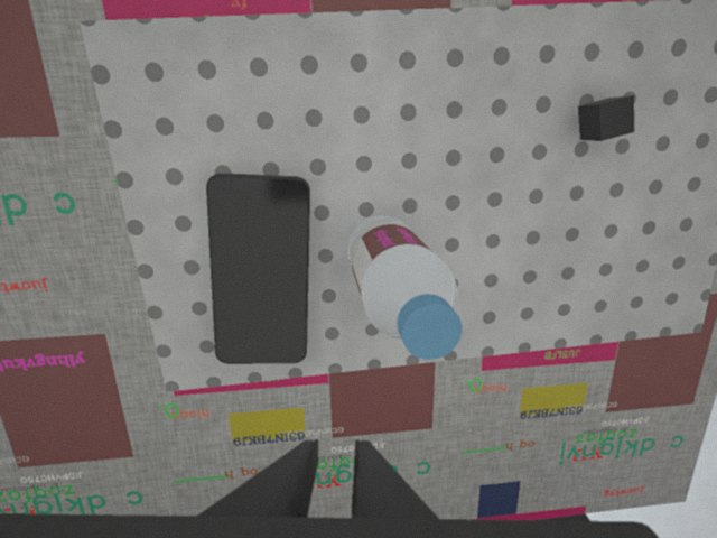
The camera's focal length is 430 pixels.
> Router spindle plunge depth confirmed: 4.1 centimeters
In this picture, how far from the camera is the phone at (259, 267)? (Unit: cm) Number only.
33.4
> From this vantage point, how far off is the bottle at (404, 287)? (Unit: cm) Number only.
22.5
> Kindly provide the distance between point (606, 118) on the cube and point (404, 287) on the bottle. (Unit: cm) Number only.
21.3
